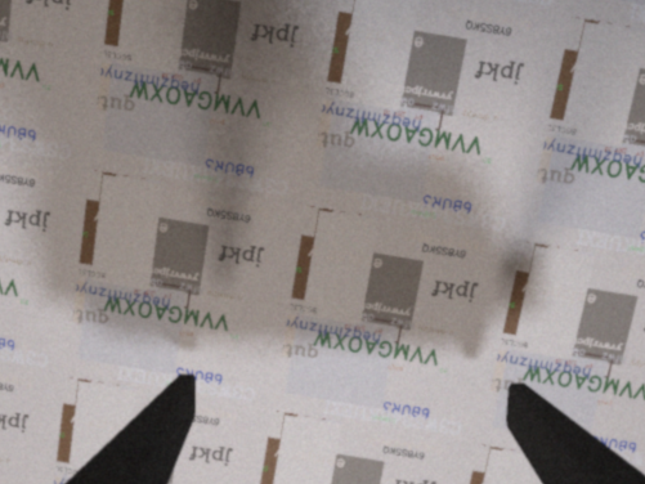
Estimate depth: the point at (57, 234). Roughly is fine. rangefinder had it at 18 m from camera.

18 m can't be right. It looks like about 18 cm.

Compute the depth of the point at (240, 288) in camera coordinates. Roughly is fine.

18 cm

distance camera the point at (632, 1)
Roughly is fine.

17 cm

